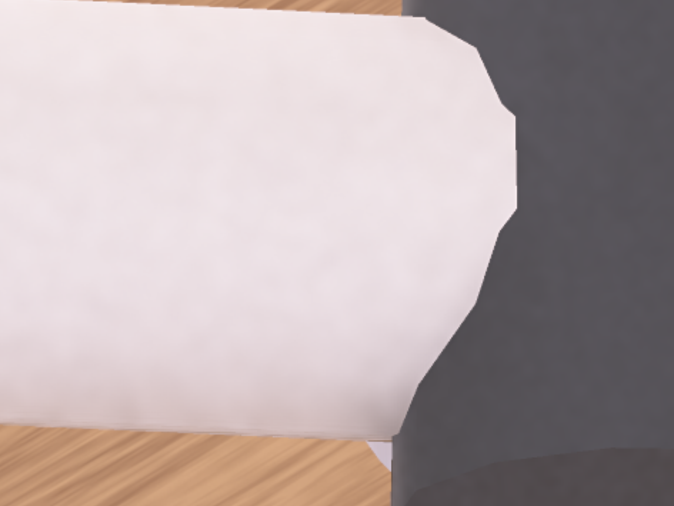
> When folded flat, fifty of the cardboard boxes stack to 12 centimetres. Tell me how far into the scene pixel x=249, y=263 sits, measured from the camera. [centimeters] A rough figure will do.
117 centimetres
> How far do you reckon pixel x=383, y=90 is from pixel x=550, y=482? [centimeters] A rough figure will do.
7 centimetres
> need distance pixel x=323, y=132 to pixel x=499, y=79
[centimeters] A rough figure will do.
3 centimetres
